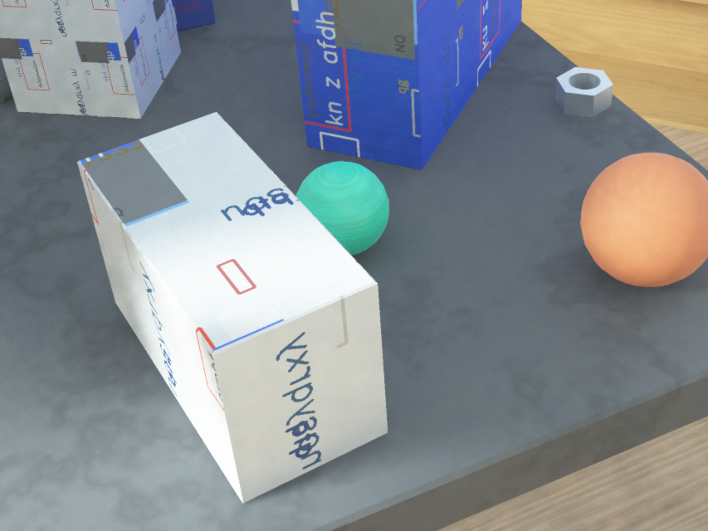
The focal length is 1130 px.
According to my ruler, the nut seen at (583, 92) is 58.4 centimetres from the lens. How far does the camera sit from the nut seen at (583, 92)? 58.4 centimetres
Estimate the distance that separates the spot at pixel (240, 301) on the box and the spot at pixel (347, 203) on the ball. ~12 centimetres
